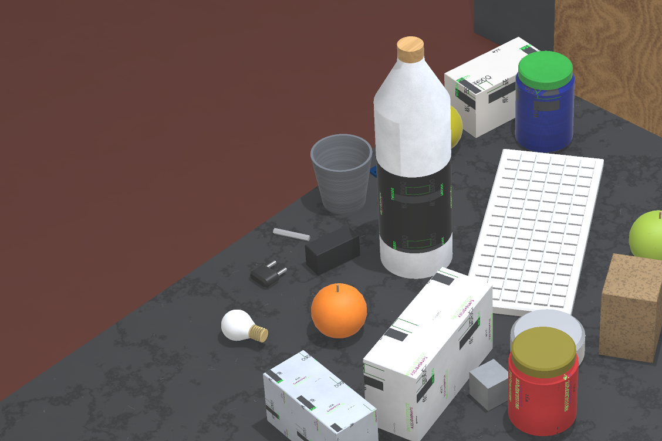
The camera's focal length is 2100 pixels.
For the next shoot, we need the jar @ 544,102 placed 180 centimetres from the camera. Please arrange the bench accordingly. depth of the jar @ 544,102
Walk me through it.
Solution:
True span ≈ 13.0 cm
Edge pixels: (544, 51), (544, 152)
Span in pixels = 152 − 51 = 101 px
Distance from the camera = focal length × true span / span in pixels = 2100 × 13.0 / 101 = 270.3 cm
